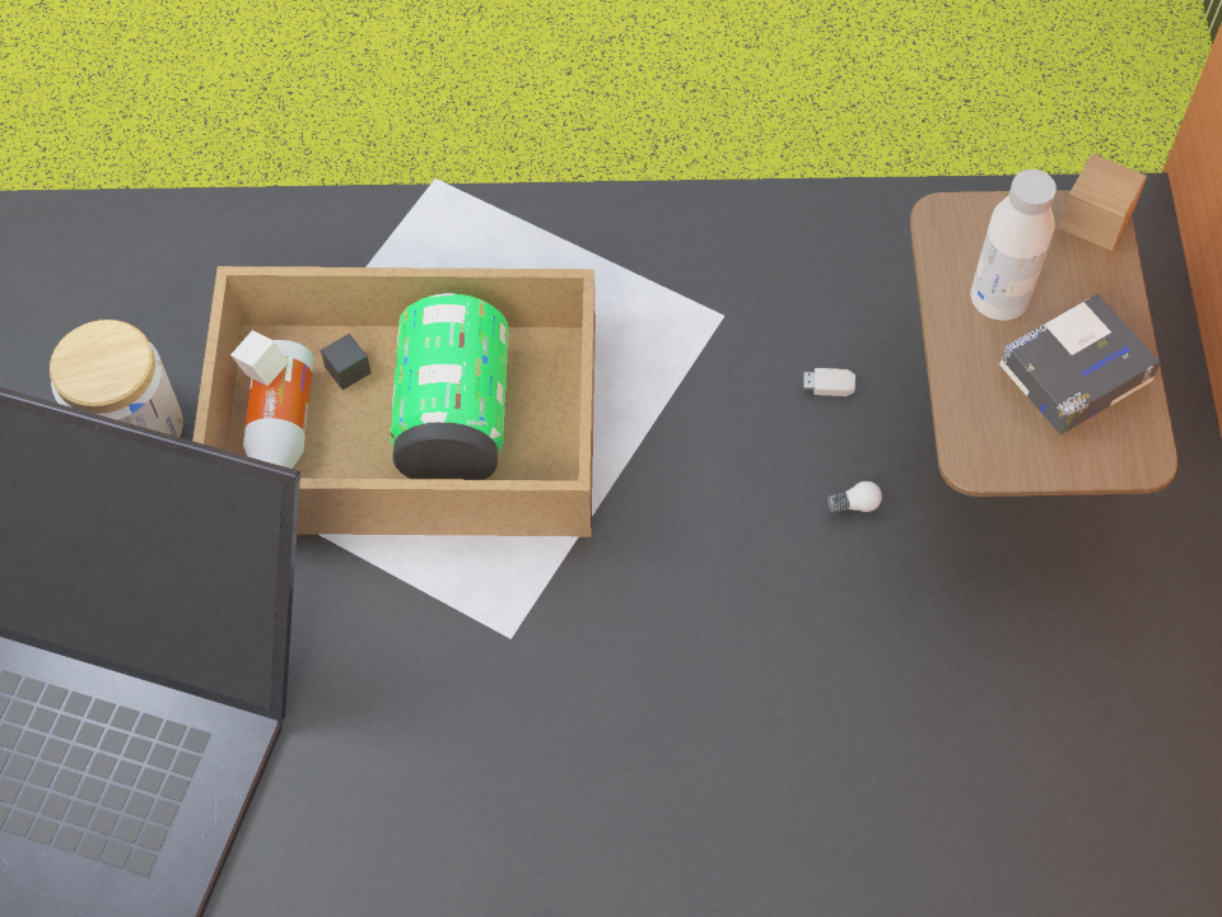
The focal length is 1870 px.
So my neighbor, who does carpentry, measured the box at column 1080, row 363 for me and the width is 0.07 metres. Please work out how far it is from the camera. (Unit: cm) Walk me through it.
Physical size ≈ 7.0 cm (your figure)
Edges: (1026, 394), (1132, 331)
Size in the image = √((1132 - 1026)² + (394 - 331)²) = 123 px
Distance = focal length · physical size / size in the image = 1870 · 7.0 / 123 = 106.4 cm
